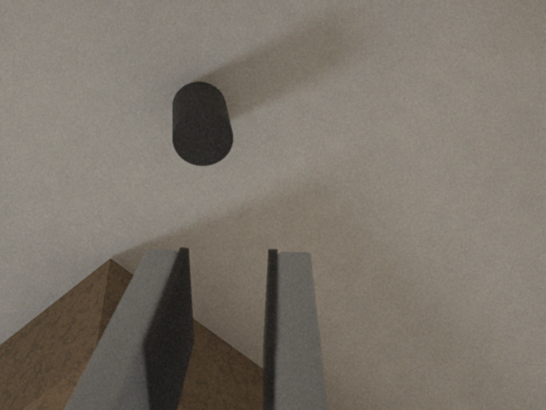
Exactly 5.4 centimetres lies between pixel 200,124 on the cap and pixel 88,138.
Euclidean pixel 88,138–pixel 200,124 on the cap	5.4 centimetres
